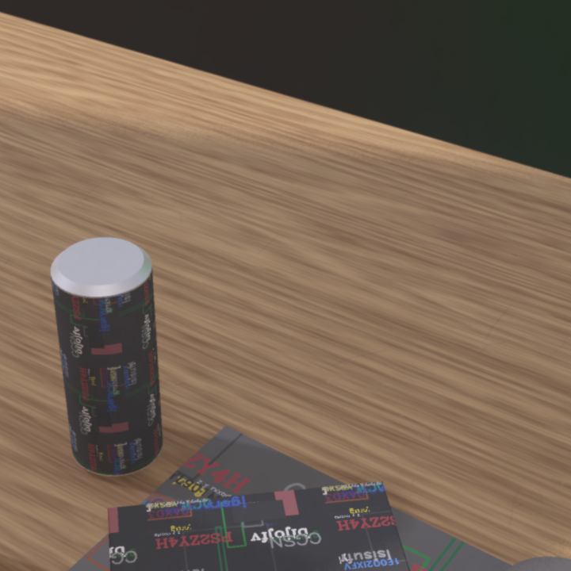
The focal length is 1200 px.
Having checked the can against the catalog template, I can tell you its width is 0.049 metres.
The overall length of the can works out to 0.132 metres.
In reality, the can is 0.049 metres wide.
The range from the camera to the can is 0.602 metres.
